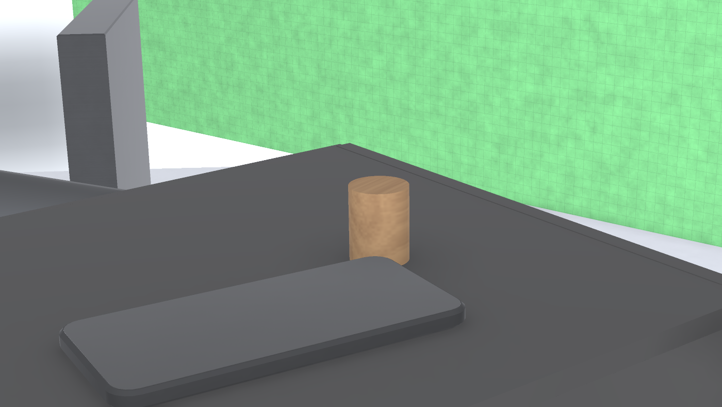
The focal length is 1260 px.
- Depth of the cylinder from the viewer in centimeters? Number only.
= 58.3
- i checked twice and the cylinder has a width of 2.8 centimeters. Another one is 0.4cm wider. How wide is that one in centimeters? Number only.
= 3.2
